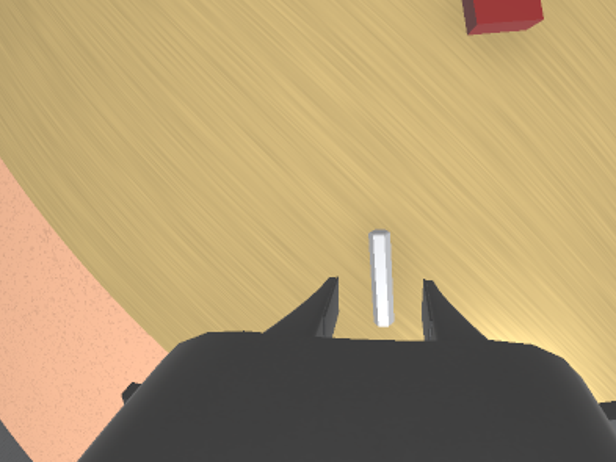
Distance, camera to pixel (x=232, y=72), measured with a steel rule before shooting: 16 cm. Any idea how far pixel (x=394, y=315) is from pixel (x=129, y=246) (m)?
Straight line: 0.12 m.
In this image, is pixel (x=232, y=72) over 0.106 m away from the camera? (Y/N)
Y.
